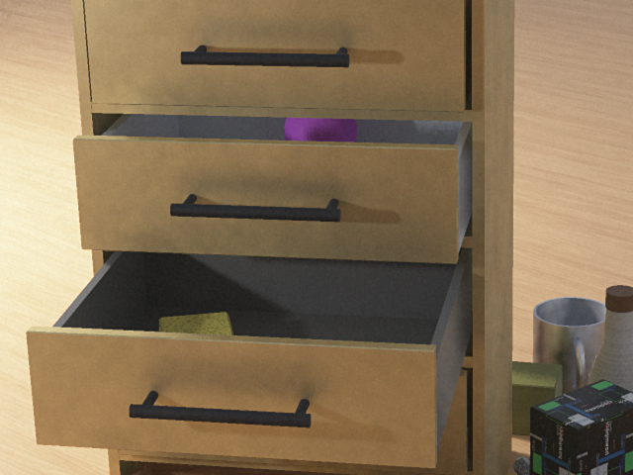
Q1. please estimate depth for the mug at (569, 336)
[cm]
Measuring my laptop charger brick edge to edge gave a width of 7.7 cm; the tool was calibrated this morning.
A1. Around 202 cm.

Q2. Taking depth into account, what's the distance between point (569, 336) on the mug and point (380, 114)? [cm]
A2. Around 58 cm.

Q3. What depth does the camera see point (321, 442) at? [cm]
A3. Around 141 cm.

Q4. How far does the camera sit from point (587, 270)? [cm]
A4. Around 243 cm.

